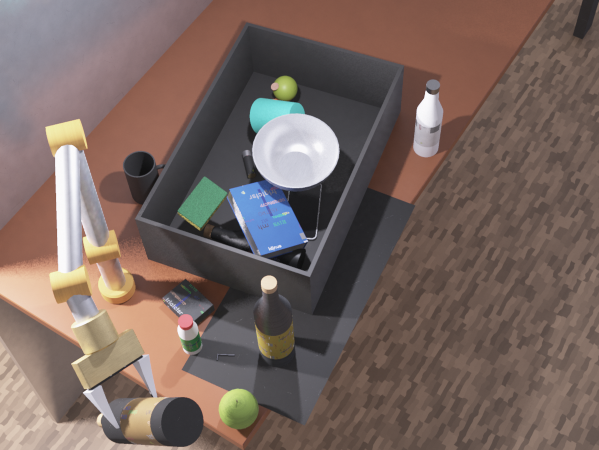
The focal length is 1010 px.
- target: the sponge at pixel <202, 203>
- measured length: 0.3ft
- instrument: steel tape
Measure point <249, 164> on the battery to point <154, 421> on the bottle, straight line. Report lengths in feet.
2.3ft

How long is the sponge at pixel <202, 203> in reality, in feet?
0.3ft

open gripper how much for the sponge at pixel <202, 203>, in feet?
0.2ft

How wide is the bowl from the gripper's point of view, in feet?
0.5ft

